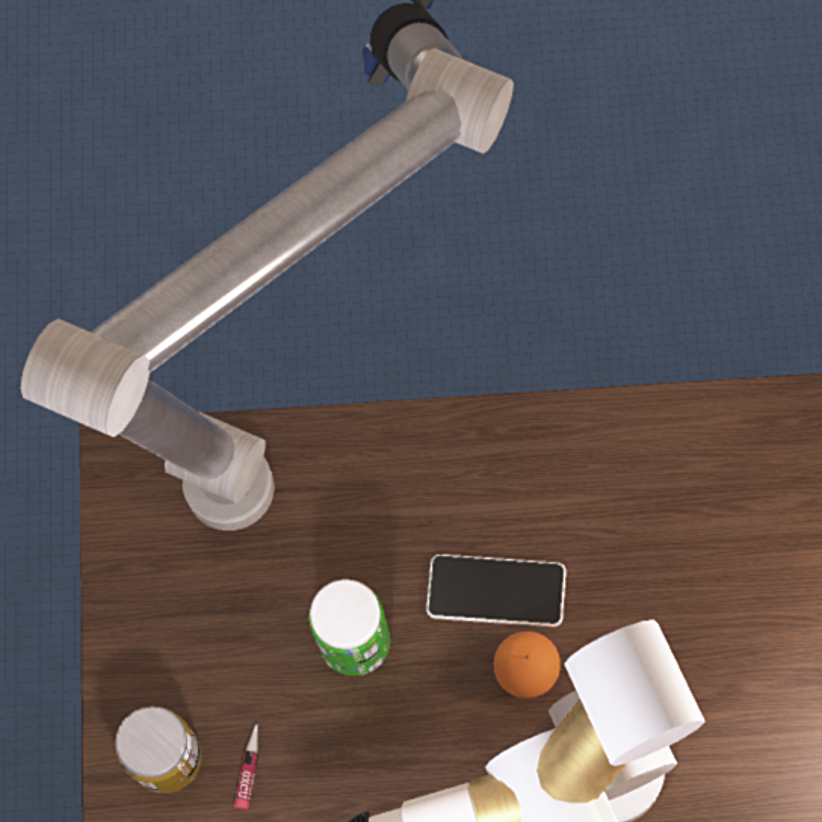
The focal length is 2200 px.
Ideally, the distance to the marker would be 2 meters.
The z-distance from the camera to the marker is 2.31 meters.
